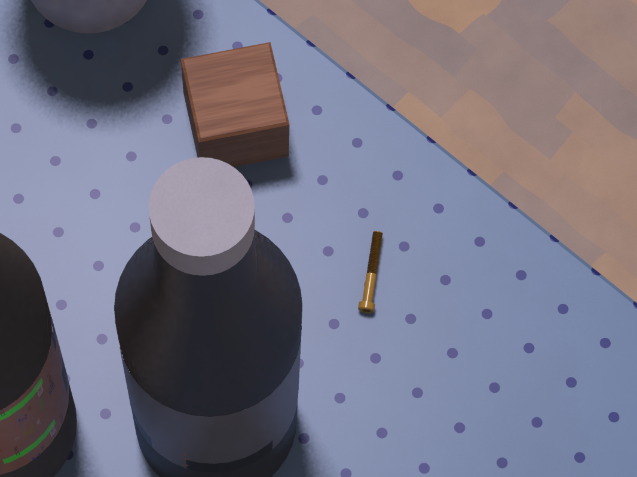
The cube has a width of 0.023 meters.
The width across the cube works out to 0.023 meters.
